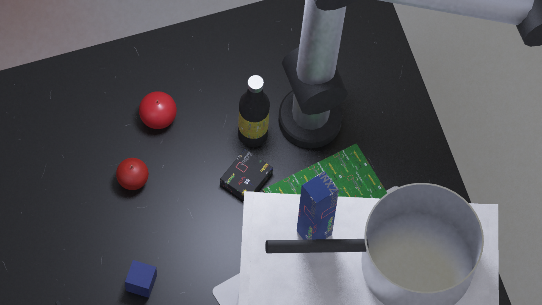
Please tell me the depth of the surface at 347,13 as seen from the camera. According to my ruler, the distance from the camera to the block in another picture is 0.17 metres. About 4.26 metres.
